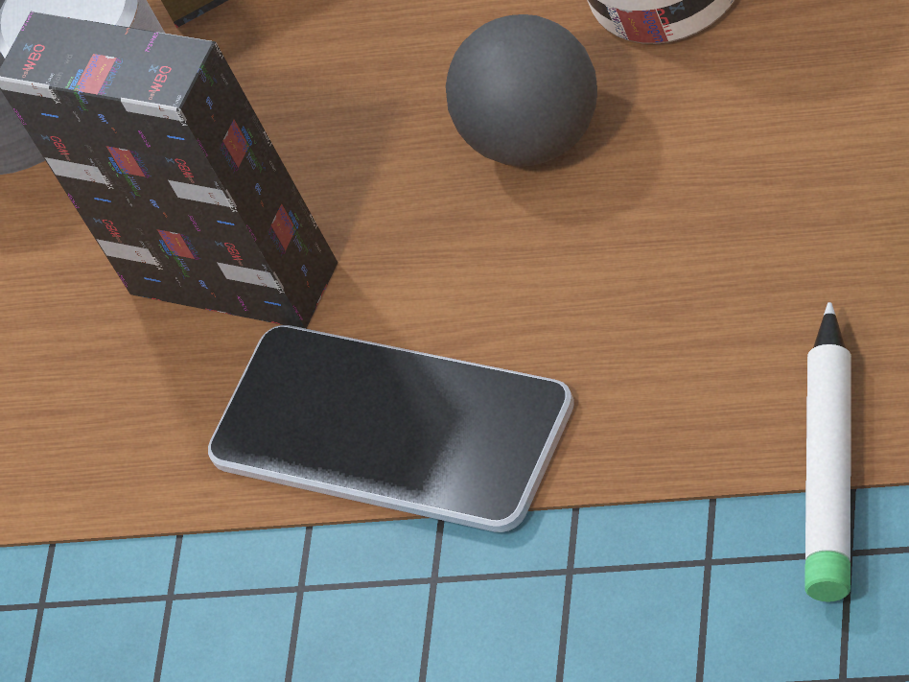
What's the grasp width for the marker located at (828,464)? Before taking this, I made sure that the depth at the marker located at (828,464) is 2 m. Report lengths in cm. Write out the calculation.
Distance = 200.0 cm (from the question)
Endpoints: (806, 451), (849, 451)
Size in pixels = 849 − 806 = 43 px
Focal length ≈ 4030 px
Actual size = distance × size in pixels ÷ focal length = 200.0 × 43 ÷ 4030 = 2.1 cm
